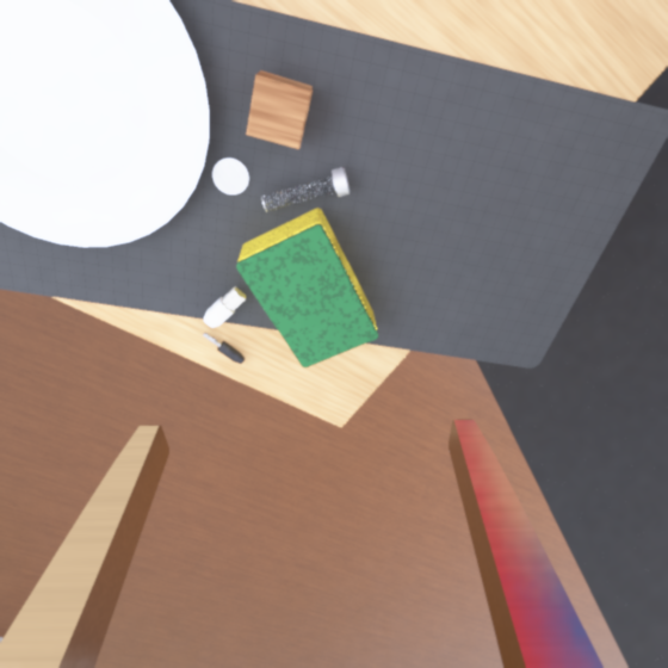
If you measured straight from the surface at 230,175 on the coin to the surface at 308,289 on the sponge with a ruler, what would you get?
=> 9.7 cm
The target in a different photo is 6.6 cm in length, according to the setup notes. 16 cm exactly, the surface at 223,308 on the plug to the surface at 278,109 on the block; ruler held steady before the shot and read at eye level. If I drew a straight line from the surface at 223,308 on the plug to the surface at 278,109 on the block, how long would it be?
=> 16 cm
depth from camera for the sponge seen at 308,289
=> 34.2 cm
